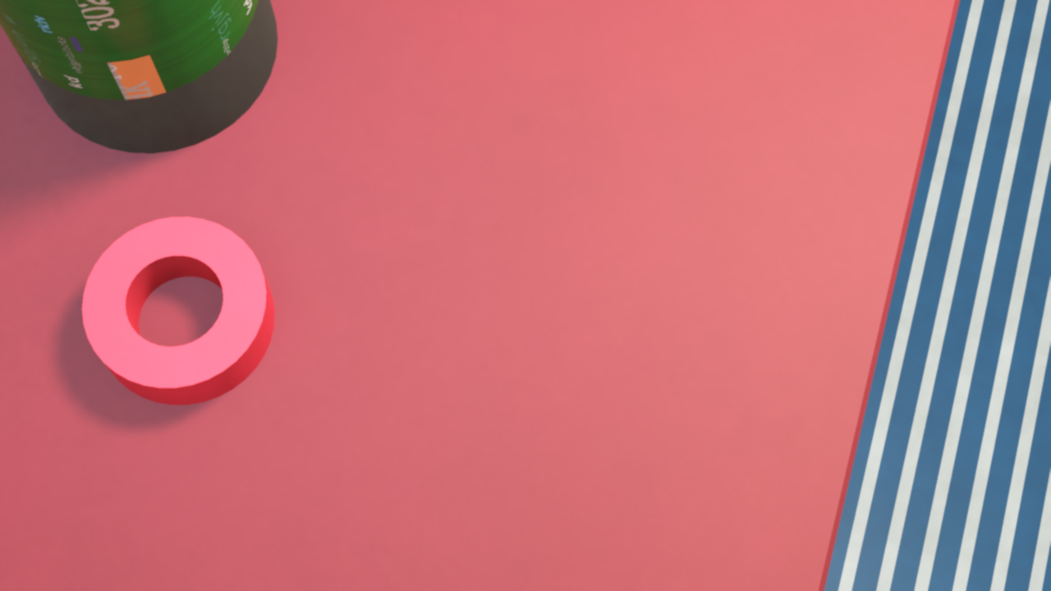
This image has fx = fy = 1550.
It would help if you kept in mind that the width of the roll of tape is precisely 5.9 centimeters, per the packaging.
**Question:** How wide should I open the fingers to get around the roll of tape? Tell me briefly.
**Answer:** Using the given value, 5.9 centimeters.

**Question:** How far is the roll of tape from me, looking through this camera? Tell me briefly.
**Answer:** It's 51.4 centimeters away.

